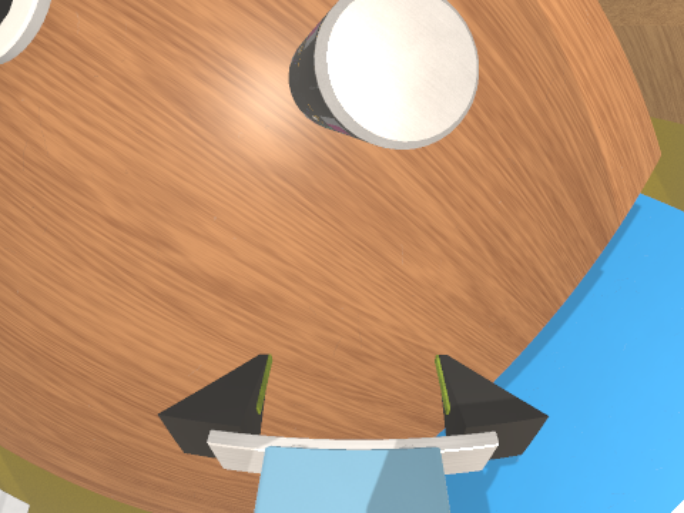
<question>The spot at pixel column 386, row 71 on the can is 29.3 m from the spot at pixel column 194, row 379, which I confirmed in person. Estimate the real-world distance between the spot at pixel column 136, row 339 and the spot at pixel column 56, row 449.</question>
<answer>24.7 centimeters</answer>
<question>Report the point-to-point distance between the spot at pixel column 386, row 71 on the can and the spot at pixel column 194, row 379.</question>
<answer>About 29.3 centimeters, going by the photo. Is 29.3 m a typo?</answer>
